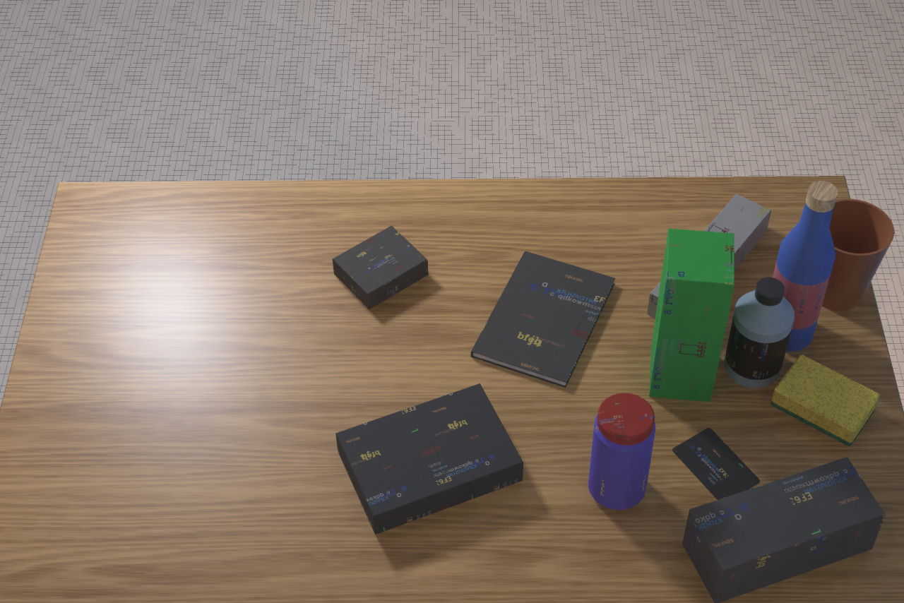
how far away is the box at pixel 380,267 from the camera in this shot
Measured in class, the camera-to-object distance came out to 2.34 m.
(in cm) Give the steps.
Distance ≈ 234.0 cm, as given
There's nothing to calculate: the depth is 234.0 cm.
